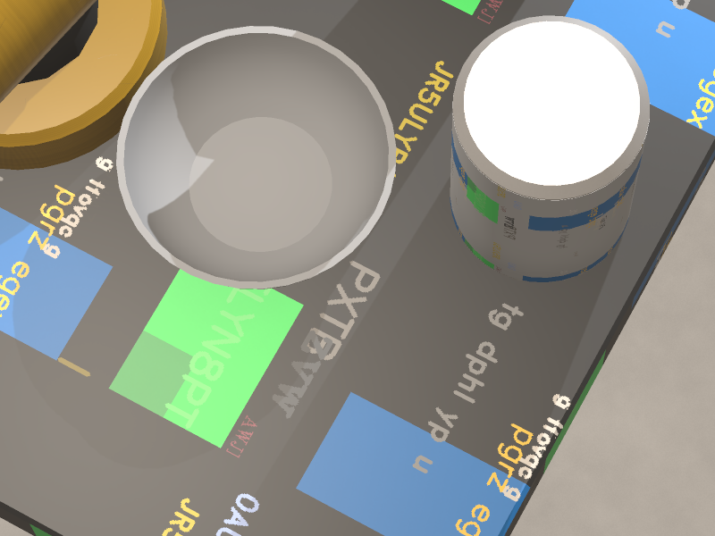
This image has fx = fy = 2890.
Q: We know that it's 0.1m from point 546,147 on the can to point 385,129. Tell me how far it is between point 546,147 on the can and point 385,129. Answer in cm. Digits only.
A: 10
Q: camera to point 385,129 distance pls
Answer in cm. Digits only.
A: 114.6
